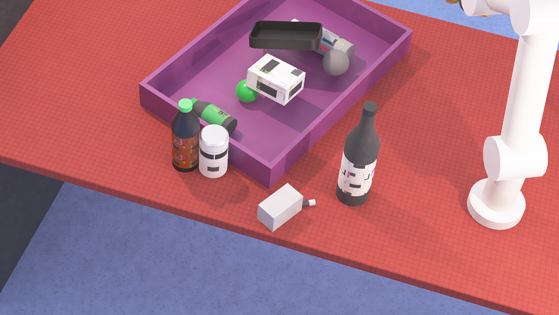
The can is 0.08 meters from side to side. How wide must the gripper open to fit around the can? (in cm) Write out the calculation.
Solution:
Physical size = 8.0 cm (your figure)
No estimate is needed, so the answer is 8.0 cm.
